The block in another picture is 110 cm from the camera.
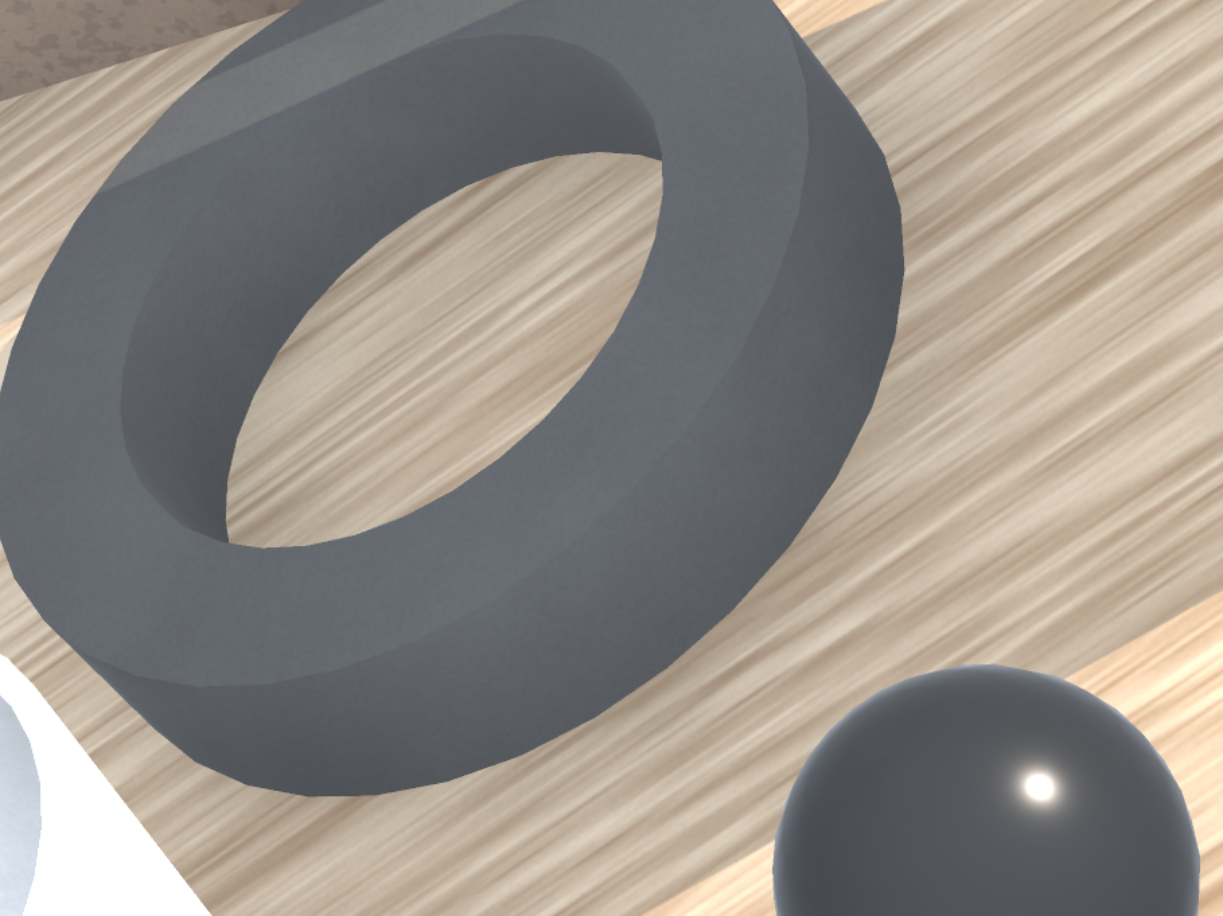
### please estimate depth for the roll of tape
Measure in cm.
60.3 cm

